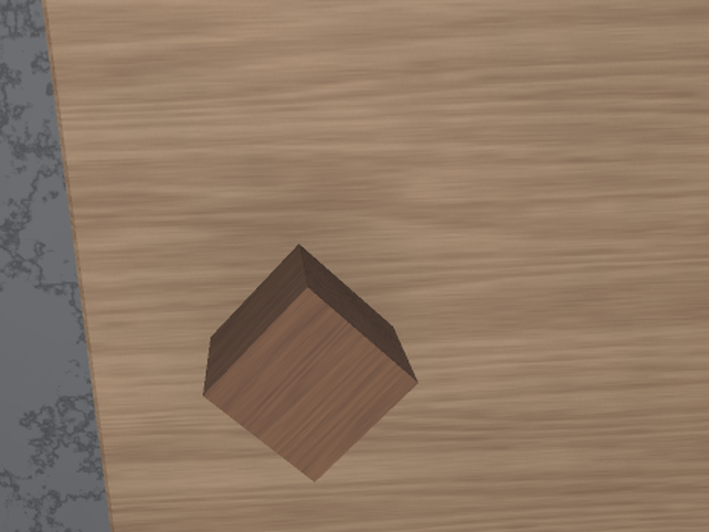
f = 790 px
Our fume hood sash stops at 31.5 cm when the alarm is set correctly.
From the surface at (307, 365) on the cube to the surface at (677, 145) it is 15.4 cm.
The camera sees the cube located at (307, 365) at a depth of 24.3 cm.
